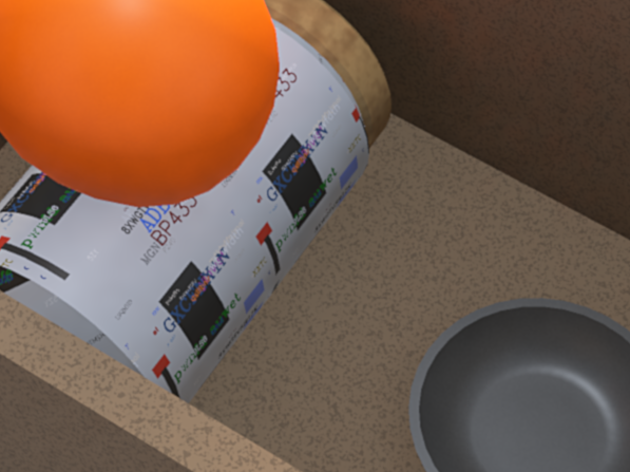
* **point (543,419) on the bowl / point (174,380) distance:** 11.9 cm.
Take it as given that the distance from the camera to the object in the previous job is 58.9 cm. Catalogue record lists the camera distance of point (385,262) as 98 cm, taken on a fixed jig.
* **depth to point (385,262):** 98 cm.
